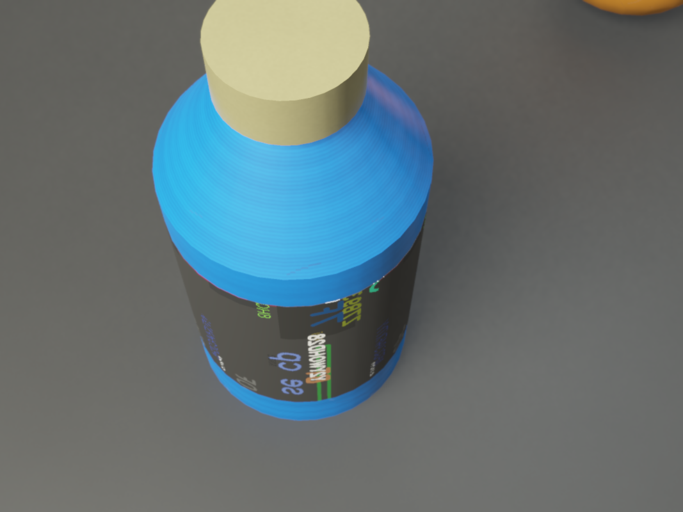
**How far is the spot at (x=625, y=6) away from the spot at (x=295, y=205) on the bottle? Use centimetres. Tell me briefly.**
About 18.2 centimetres.

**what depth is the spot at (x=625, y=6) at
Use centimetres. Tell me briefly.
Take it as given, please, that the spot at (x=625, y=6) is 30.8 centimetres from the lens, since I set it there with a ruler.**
30.8 centimetres from the camera.

